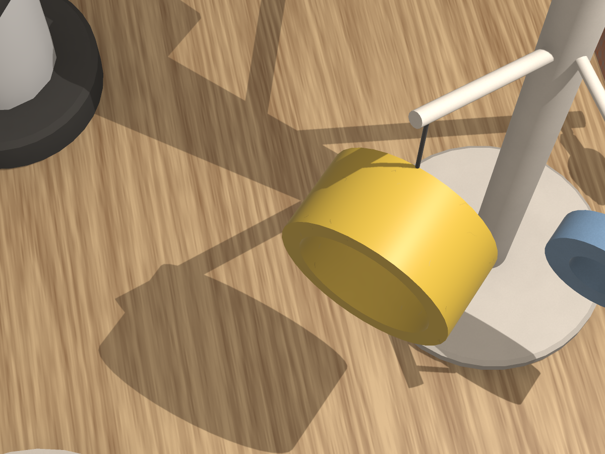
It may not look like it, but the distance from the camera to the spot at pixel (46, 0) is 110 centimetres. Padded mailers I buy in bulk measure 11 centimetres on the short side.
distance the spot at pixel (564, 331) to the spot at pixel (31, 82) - 49 centimetres
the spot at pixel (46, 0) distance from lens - 110 centimetres
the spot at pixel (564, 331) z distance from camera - 101 centimetres
